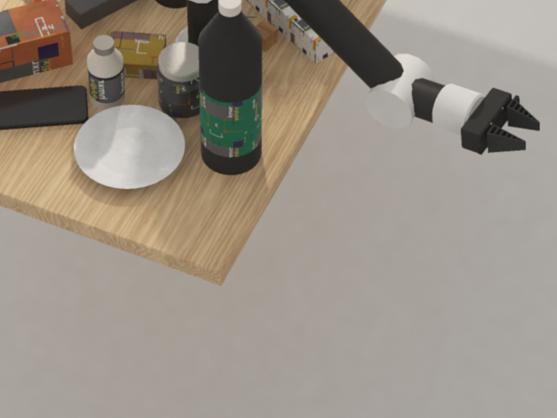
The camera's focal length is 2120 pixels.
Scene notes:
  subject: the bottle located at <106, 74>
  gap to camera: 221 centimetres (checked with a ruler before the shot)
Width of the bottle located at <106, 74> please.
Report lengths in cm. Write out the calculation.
Depth ≈ 221.0 cm (given)
Opposite edges: (87, 73), (123, 70)
Size in the image = √((123 − 87)² + (73 − 70)²) = 36 px
Physical size = depth × size in the image / focal length = 221.0 × 36 / 2120 = 3.8 cm
